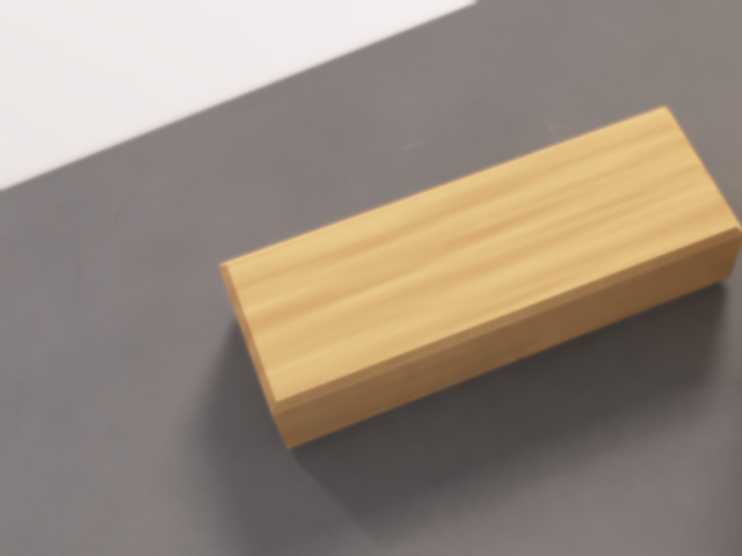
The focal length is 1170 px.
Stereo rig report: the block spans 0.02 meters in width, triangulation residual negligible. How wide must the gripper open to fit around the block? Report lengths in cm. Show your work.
Real size = 2.0 cm (given)
So the width is 2.0 cm.
